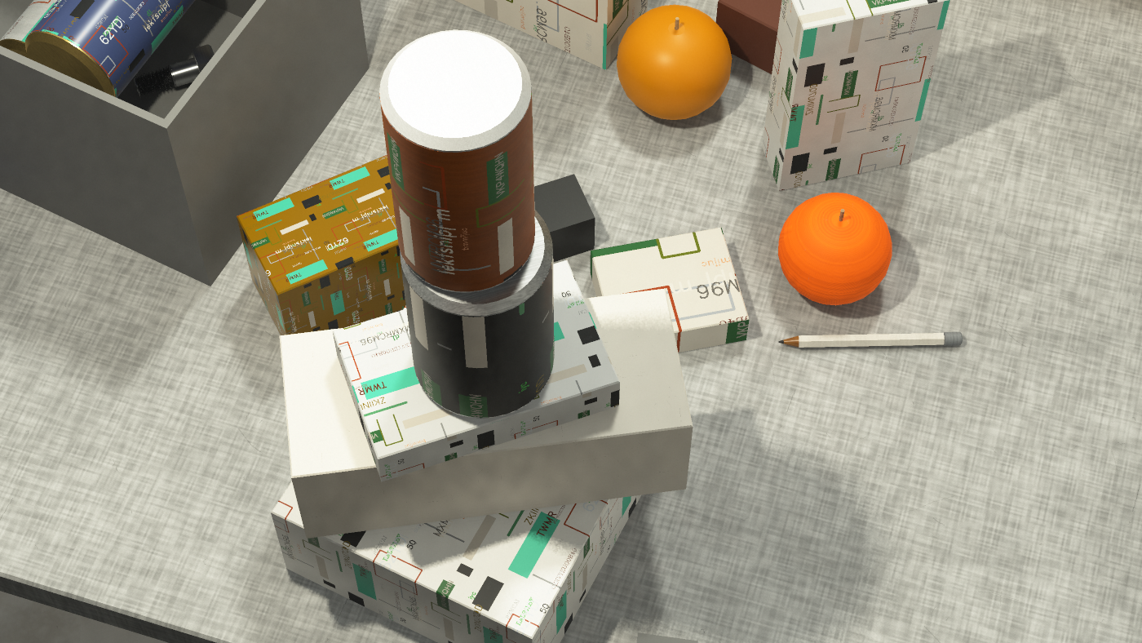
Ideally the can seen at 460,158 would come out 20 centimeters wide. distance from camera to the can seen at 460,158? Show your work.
Physical size ~ 6.4 cm
Edge pixels: (388, 164), (533, 158)
Apparent size = sqrt((533 - 388)**2 + (164 - 158)**2) = 145 px
Focal length ~ 2060 px
Depth = focal length * physical size / apparent size = 2060 * 6.4 / 145 = 90.9 cm
